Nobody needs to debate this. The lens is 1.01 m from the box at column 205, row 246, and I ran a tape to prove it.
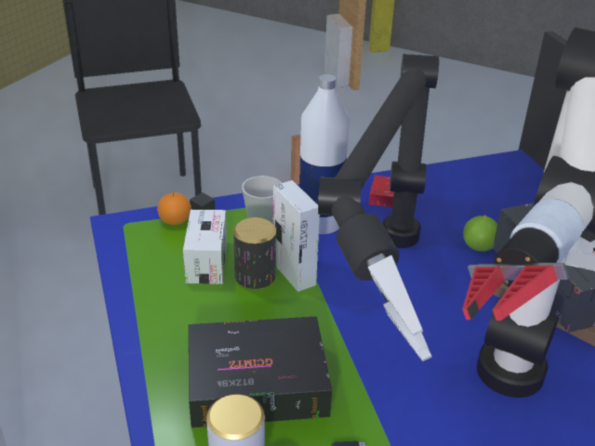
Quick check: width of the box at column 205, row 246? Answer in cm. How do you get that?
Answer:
Depth = 101.0 cm (given)
Endpoints: (183, 247), (226, 247)
Apparent size = 226 - 183 = 43 px
Focal length: about 760 px
Physical size = depth * apparent size / focal length = 101.0 * 43 / 760 = 5.7 cm
